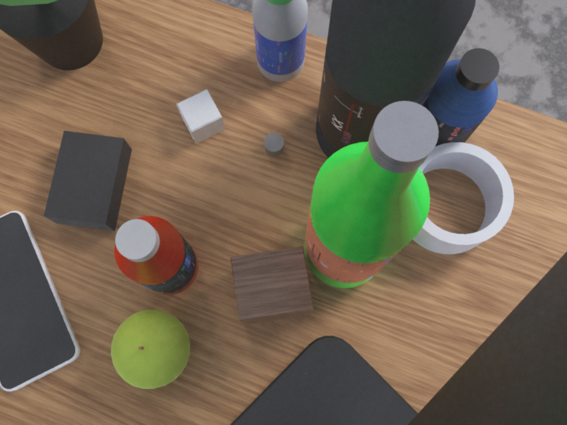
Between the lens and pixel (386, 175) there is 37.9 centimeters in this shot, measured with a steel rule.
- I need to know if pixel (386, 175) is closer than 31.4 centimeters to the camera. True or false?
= false
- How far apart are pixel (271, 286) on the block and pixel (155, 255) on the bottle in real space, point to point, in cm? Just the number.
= 13
